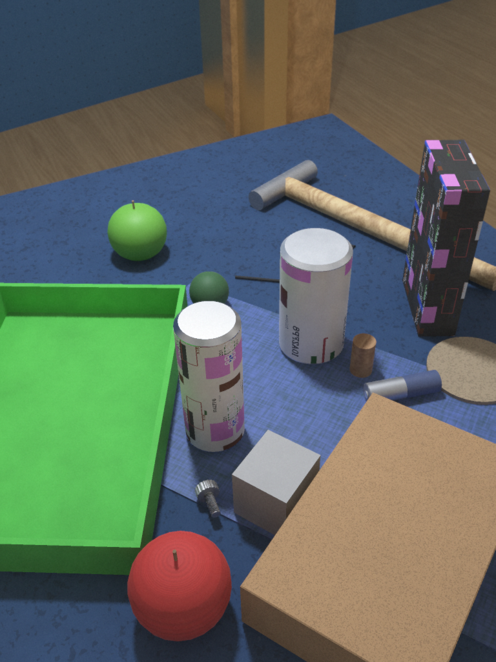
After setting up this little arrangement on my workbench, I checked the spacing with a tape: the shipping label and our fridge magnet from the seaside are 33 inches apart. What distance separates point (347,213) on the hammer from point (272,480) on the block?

About 17.1 inches

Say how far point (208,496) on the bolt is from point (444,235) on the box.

About 12.4 inches

